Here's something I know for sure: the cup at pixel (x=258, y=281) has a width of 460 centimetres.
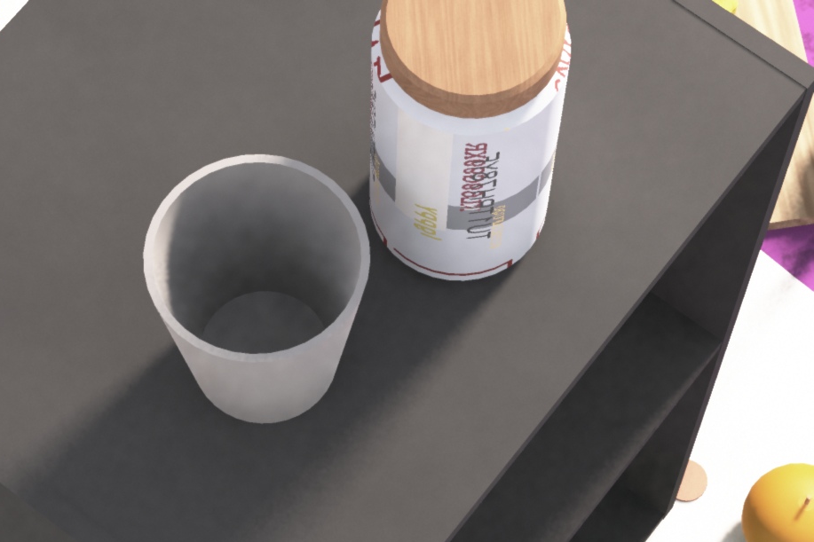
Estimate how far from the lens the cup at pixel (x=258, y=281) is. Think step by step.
460 centimetres can't be right, so I'll go by the picture.
True size ≈ 7.5 cm
Endpoints: (145, 246), (353, 319)
Apparent size = √((353 - 145)² + (319 - 246)²) = 220 px
Focal length ≈ 2780 px
Depth = focal length · true size / apparent size = 2780 · 7.5 / 220 = 94.8 cm
